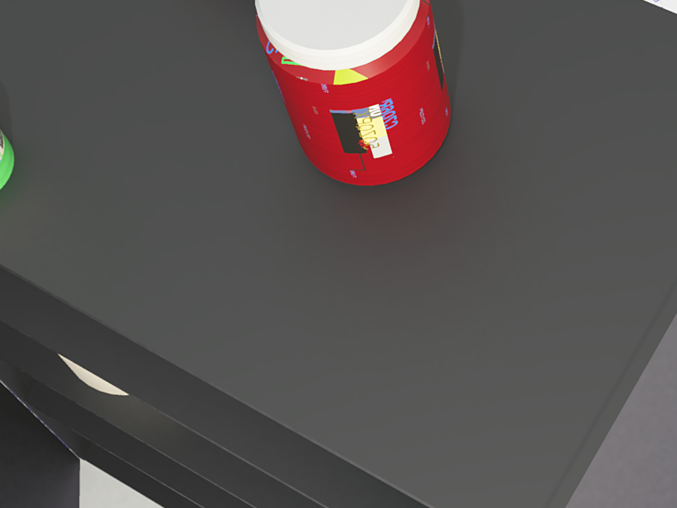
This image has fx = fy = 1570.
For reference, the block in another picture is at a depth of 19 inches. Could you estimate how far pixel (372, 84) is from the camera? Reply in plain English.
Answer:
27.5 inches or so.
